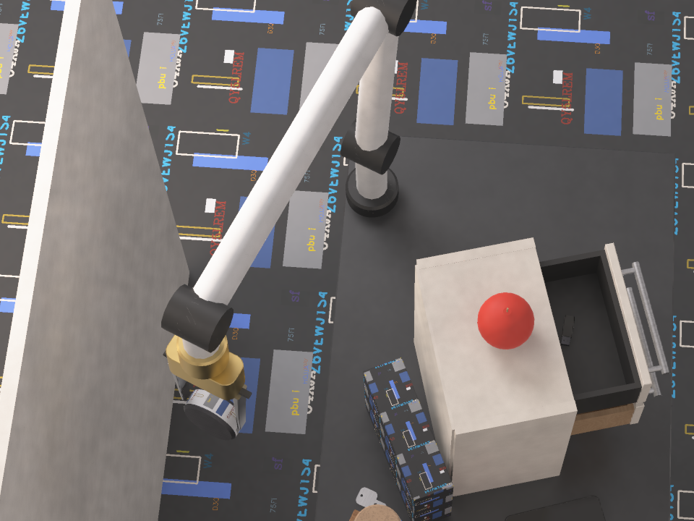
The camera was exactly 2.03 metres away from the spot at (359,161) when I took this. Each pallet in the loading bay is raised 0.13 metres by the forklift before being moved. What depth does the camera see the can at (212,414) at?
Around 1.9 metres.

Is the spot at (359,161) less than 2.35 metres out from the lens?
Yes.

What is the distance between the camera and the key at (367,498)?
Around 2.01 metres.

